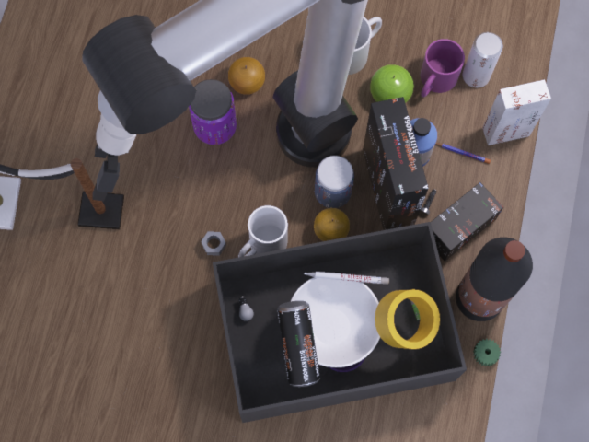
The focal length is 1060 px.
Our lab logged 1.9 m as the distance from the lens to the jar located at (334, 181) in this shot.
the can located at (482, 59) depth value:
2 m.
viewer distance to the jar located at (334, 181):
1.9 m.
